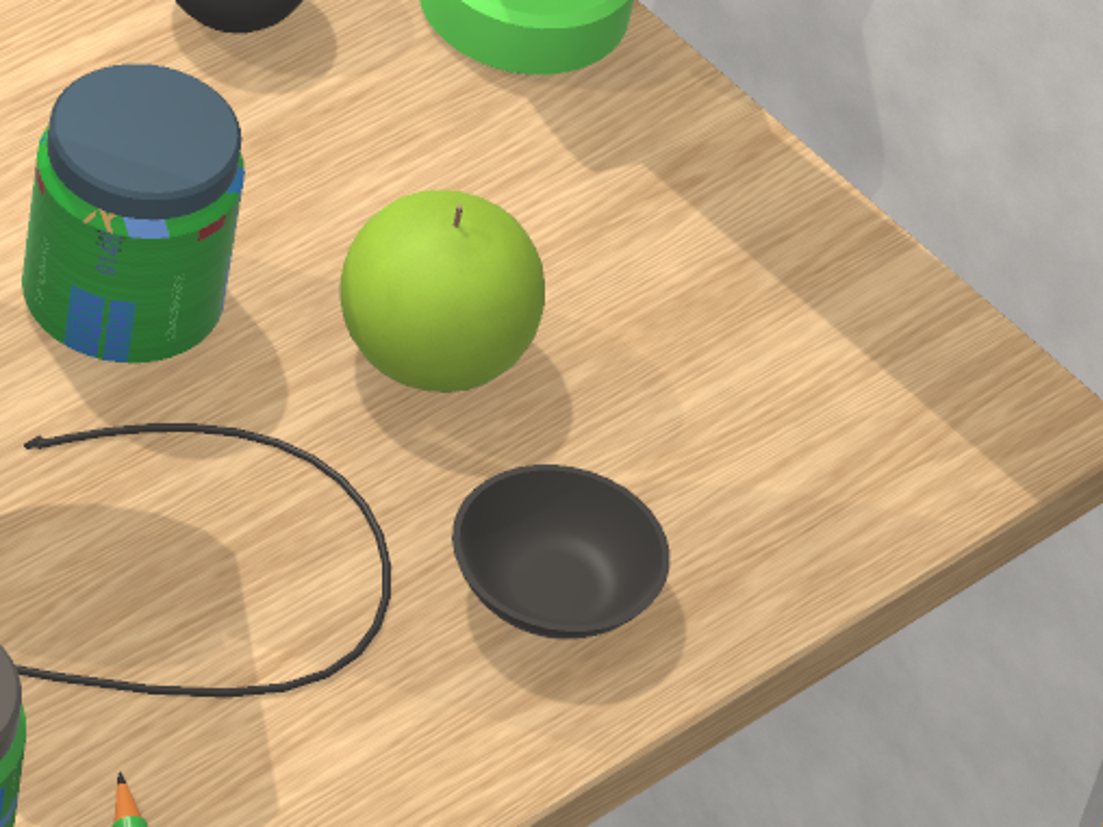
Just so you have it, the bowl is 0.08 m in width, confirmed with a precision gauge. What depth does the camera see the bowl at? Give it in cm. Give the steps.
True size = 8.0 cm, as given
Opposite edges: (489, 480), (629, 619)
Apparent size = √((629 − 489)² + (619 − 480)²) = 197 px
Focal length ≈ 5540 px
Depth = focal length × true size / apparent size = 5540 × 8.0 / 197 = 225.0 cm
